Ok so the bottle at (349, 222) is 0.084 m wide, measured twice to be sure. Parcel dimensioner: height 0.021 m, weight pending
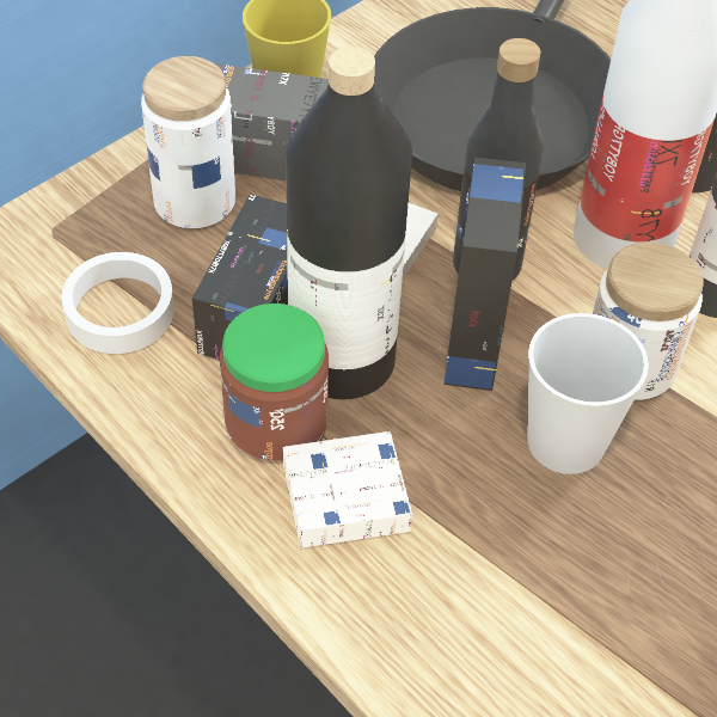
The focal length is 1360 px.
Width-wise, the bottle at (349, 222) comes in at 0.084 m.
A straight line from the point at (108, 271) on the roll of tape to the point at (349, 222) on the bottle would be 0.309 m long.
